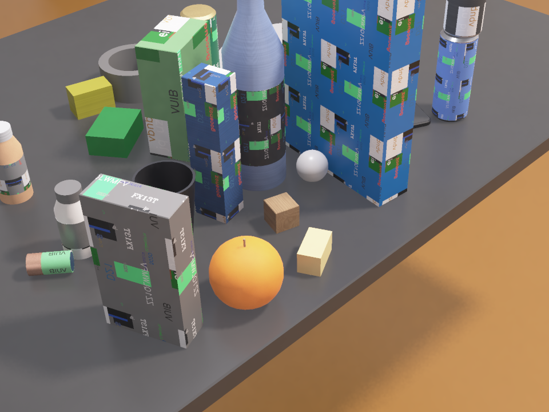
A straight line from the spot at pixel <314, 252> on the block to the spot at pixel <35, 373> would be 13 in long.
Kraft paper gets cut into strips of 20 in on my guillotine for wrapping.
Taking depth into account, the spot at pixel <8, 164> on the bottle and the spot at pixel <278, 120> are 13 in apart.
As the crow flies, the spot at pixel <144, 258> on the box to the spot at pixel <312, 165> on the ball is 13 in.
